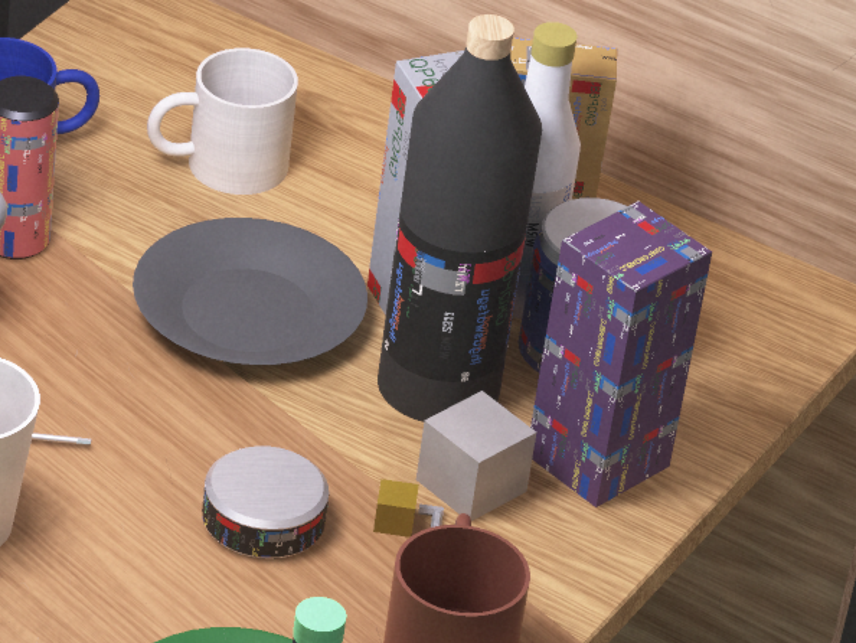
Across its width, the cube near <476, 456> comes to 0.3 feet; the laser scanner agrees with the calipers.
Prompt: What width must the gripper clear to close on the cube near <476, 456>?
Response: 0.3 feet

